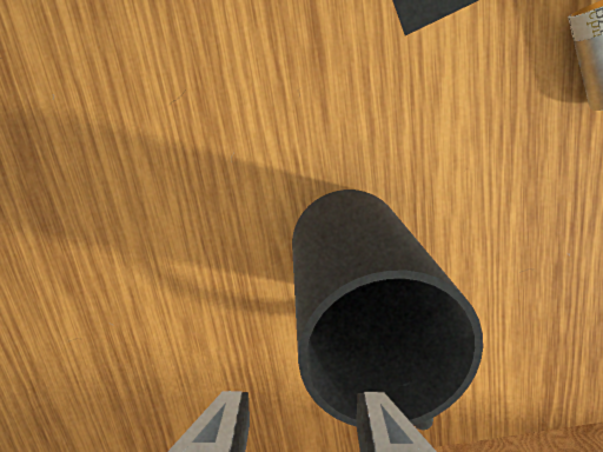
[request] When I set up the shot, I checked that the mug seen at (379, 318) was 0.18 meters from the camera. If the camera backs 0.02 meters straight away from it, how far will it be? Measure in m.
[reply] 0.2 meters
